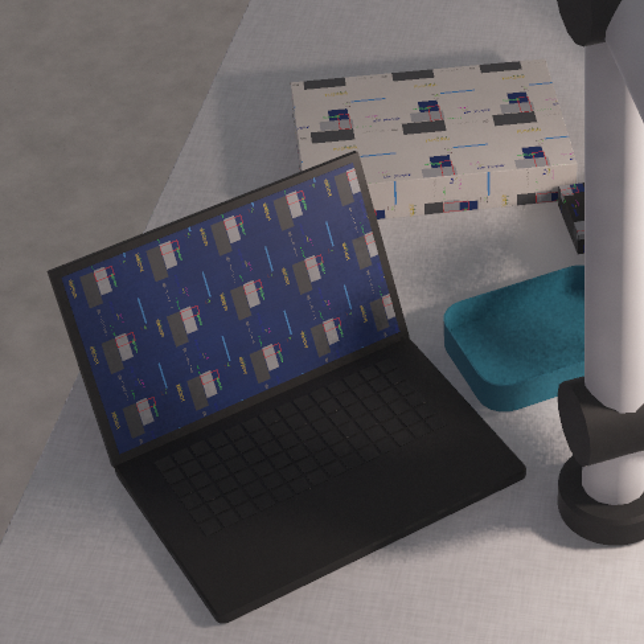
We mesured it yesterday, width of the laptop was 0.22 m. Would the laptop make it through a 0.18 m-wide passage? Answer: No.
